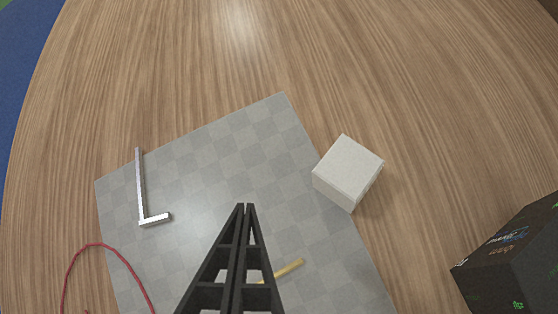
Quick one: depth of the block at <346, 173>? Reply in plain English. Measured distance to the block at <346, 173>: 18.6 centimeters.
From what you told me, 18.6 centimeters.

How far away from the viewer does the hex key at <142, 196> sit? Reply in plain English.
Depth: 23.3 centimeters.

